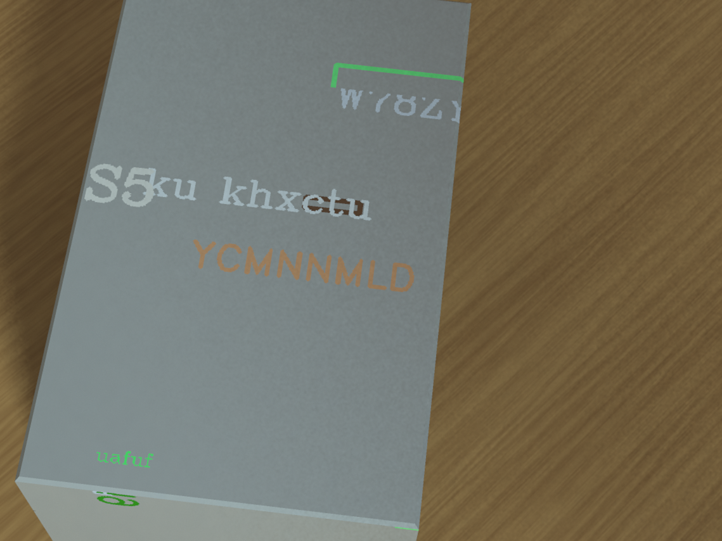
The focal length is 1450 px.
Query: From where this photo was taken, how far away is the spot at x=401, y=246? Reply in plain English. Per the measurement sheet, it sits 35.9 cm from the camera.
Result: The depth is 35.9 cm.
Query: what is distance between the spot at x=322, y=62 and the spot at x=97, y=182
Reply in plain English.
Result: It comes to 6.7 cm.
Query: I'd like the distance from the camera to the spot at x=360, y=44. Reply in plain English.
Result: 38.4 cm from the camera.
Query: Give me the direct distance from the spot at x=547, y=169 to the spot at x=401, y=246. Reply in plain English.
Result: I get 11.7 cm.
